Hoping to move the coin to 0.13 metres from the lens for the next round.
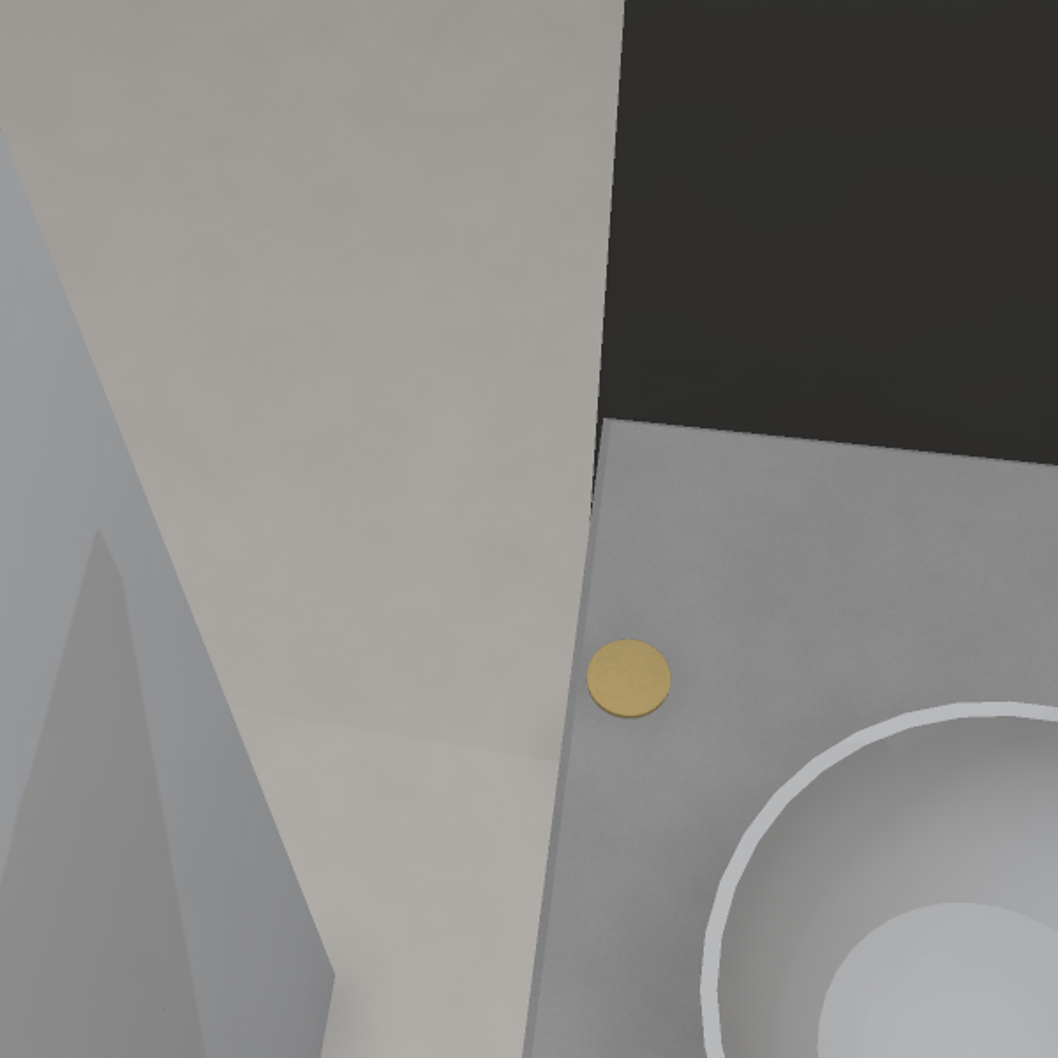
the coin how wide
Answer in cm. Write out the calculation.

Depth ≈ 38.4 cm
Endpoints: (599, 650), (657, 707)
Size in the image = √((657 - 599)² + (707 - 650)²) = 81 px
Focal length ≈ 1730 px
Actual size = depth · size in the image / focal length = 38.4 · 81 / 1730 = 1.8 cm
